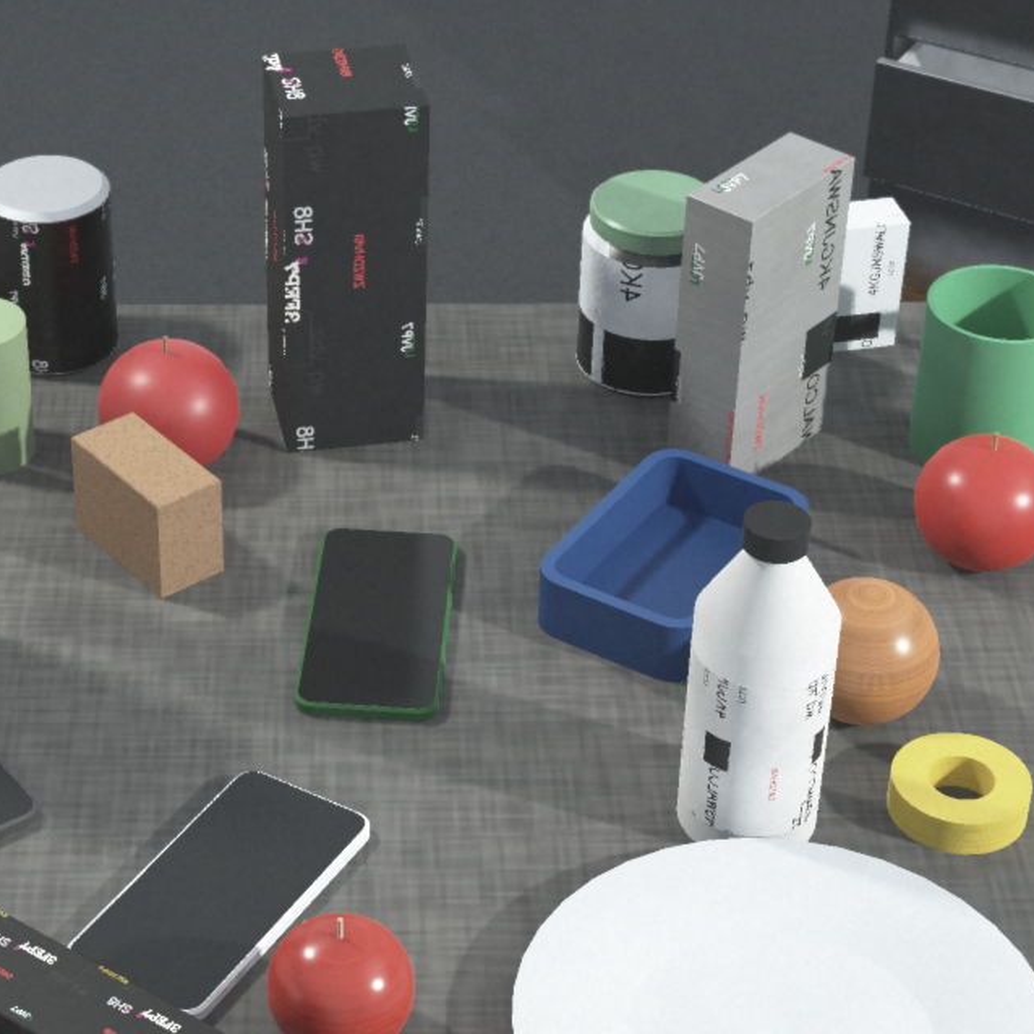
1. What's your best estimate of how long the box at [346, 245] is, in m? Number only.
0.22
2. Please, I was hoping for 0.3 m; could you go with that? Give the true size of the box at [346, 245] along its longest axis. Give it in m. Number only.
0.22
